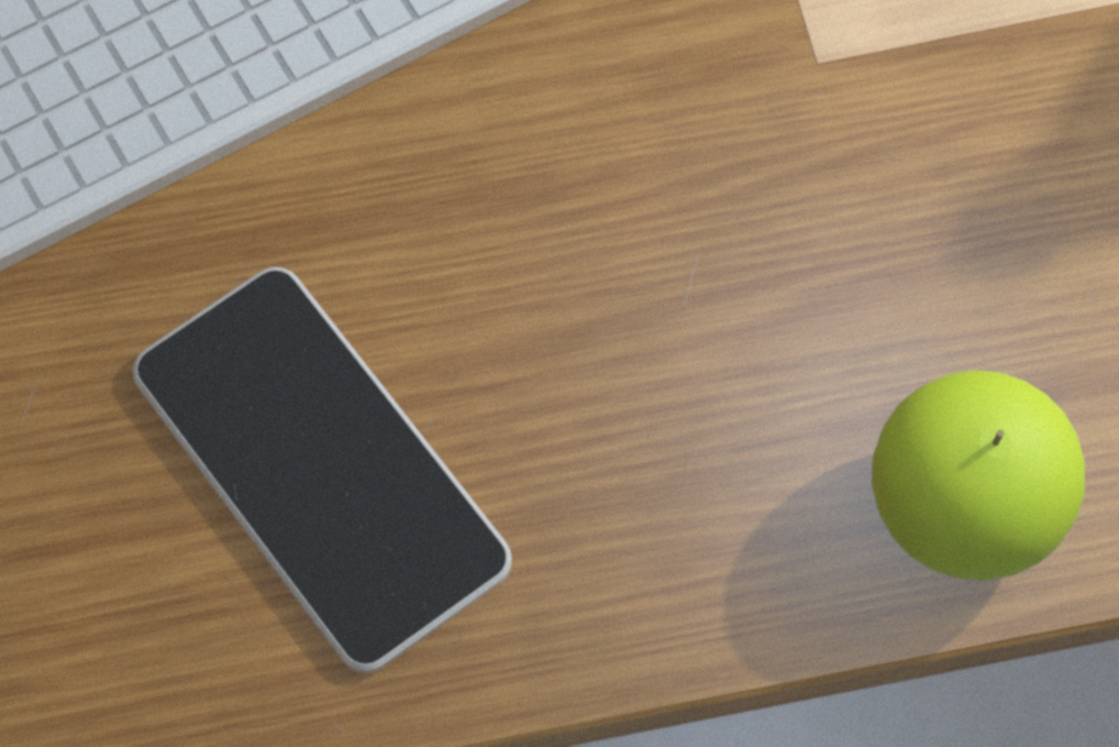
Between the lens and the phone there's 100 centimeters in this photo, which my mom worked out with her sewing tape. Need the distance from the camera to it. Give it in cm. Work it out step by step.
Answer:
Distance ≈ 100.0 cm (given)
No estimate is needed, so the answer is 100.0 cm.
